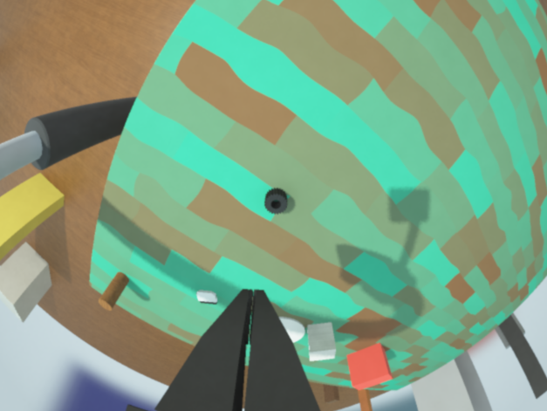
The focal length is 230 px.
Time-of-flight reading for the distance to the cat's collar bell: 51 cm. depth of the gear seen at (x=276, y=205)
26.8 cm
